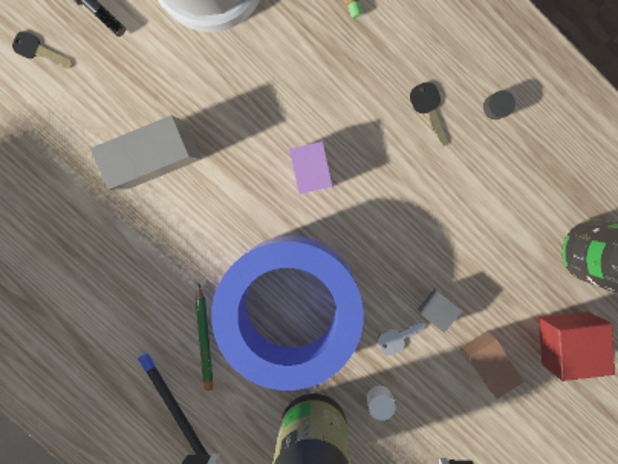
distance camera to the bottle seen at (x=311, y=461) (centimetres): 36.4
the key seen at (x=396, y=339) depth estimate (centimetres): 46.1
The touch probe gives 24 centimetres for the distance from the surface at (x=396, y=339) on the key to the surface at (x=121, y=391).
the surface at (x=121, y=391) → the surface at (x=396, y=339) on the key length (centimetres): 24
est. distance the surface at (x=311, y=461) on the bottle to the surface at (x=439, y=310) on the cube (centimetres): 15.6
